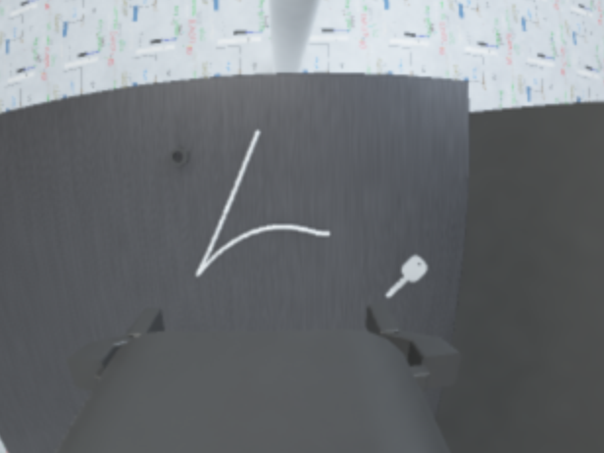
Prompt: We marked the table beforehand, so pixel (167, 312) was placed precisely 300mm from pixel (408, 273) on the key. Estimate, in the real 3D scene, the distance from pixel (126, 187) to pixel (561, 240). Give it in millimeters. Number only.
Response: 698

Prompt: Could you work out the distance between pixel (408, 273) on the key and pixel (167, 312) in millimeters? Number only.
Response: 300

